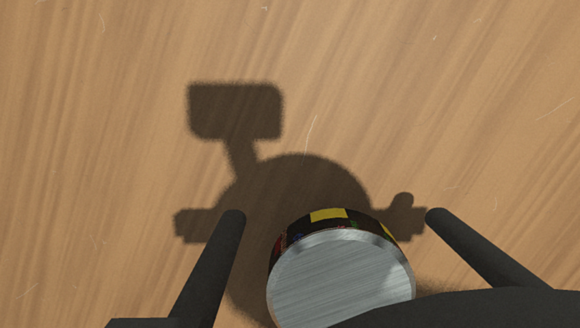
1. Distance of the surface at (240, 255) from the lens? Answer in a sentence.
The z-distance from the camera to the surface at (240, 255) is 201 mm.
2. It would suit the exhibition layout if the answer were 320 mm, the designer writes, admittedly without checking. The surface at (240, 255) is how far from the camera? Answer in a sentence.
Measured from the camera, the surface at (240, 255) is 201 mm away.
